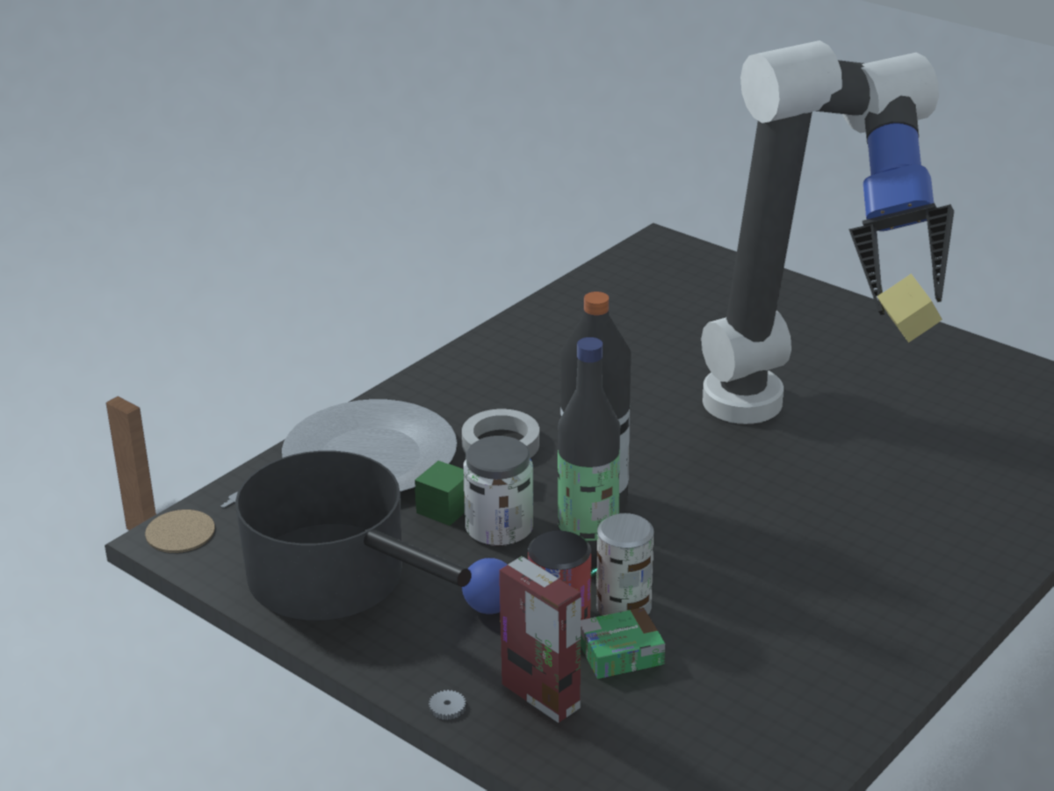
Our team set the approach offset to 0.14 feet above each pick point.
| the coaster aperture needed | 0.3 feet |
